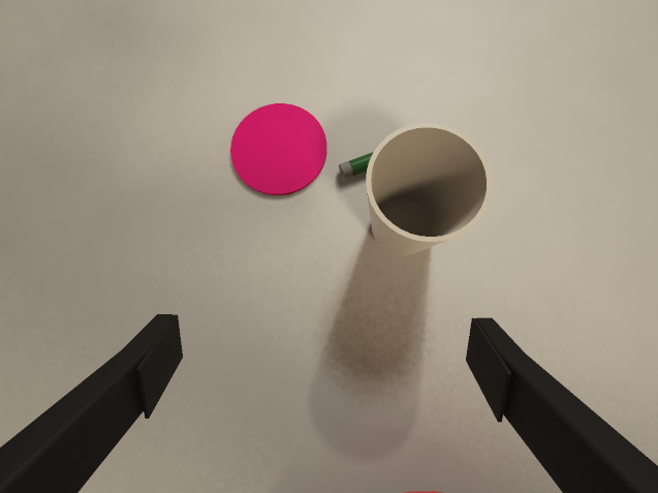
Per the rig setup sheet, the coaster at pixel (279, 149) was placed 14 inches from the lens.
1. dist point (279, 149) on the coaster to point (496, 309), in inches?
~8.7 inches
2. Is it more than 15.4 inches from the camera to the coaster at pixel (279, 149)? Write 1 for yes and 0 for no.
0
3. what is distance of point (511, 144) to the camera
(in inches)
~13.9 inches
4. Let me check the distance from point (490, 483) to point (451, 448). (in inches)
~1.4 inches
